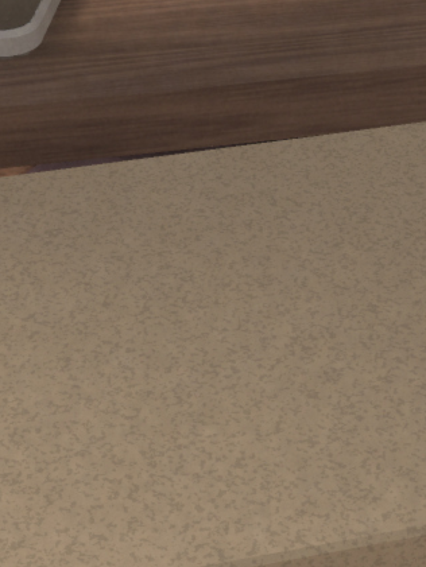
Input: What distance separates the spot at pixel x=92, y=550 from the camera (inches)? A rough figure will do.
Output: 6
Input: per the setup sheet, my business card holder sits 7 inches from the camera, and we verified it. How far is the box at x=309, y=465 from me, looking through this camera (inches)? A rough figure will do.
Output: 7
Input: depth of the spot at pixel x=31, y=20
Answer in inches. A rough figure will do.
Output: 14
